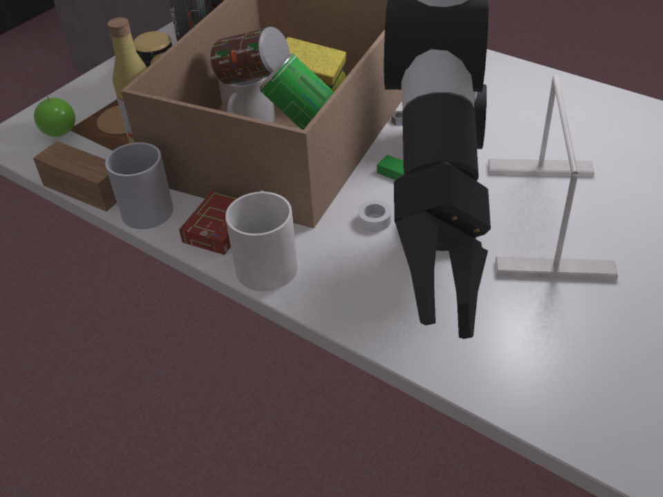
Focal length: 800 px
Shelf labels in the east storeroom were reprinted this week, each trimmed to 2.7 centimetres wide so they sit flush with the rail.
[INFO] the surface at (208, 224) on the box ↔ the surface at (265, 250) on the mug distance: 15.1 centimetres
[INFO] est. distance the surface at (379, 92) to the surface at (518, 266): 38.7 centimetres
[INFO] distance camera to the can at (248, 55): 122.2 centimetres
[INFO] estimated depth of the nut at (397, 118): 134.9 centimetres
